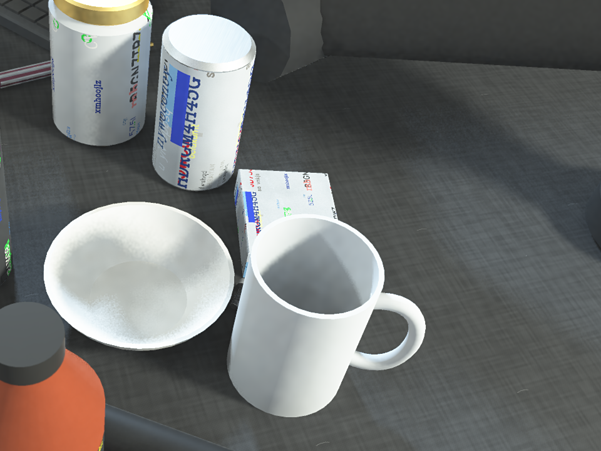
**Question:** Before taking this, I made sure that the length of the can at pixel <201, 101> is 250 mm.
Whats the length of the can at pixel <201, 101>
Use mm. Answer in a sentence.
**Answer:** The span of the can at pixel <201, 101> along its longest direction is 250 mm.

